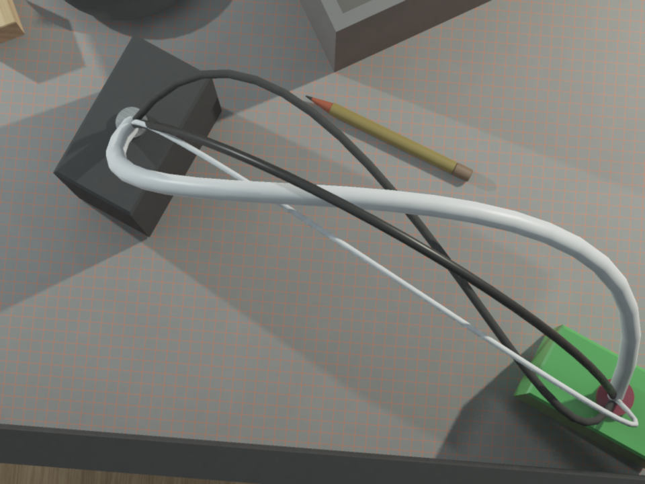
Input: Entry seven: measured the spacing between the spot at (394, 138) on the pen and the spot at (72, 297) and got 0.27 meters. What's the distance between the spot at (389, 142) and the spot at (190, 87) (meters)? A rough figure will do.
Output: 0.18
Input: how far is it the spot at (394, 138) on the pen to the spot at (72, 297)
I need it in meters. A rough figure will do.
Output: 0.27
